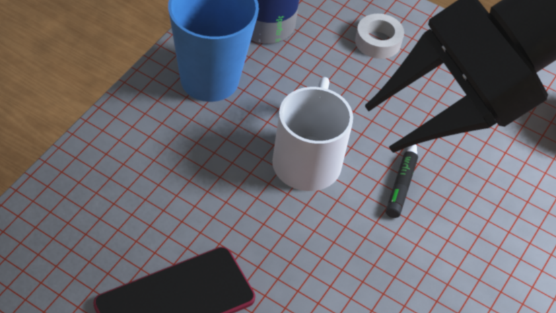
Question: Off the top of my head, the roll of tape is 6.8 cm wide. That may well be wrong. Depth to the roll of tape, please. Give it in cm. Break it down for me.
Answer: True span ≈ 5.1 cm
Edge pixels: (356, 30), (401, 41)
Span in pixels = sqrt((401 - 356)^2 + (41 - 30)^2) = 46 px
Focal length ≈ 980 px
Depth = focal length * true span / span in pixels = 980 * 5.1 / 46 = 108.7 cm
